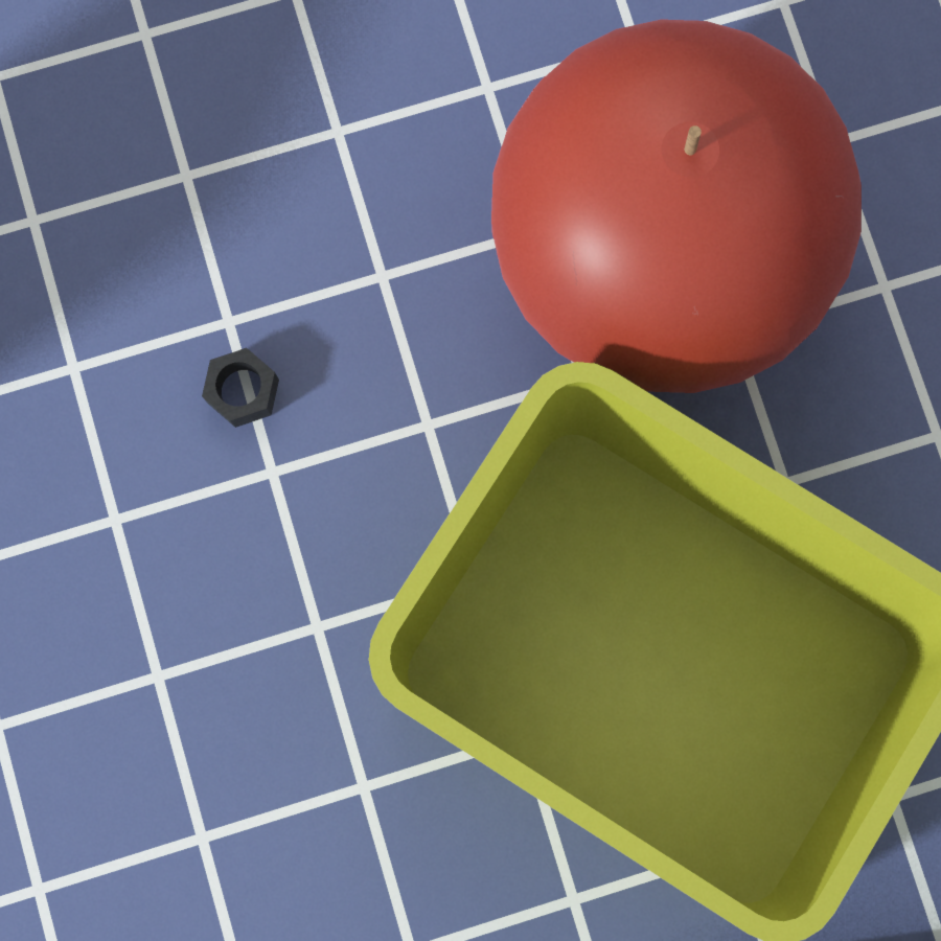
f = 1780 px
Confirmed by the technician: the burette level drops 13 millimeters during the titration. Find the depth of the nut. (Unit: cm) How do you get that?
True size ≈ 2.0 cm
Endpoints: (210, 361), (271, 413)
Apparent size = √((271 − 210)² + (413 − 361)²) = 80 px
Distance from the camera = focal length × true size / apparent size = 1780 × 2.0 / 80 = 44.5 cm
